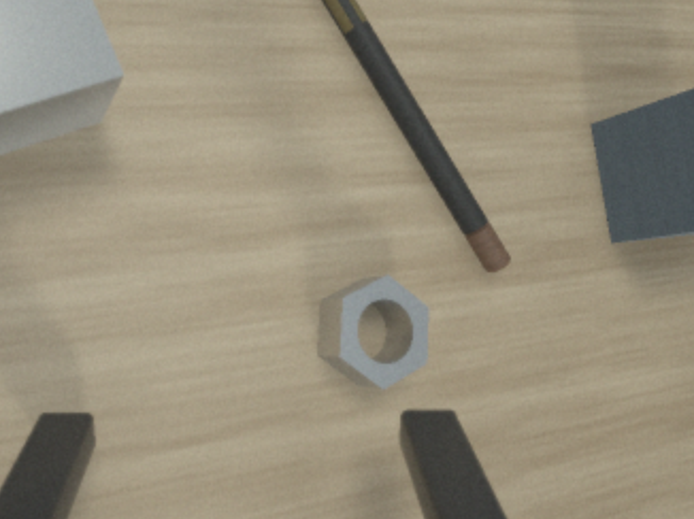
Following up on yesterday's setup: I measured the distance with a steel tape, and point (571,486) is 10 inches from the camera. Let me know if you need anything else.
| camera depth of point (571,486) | 10 inches |
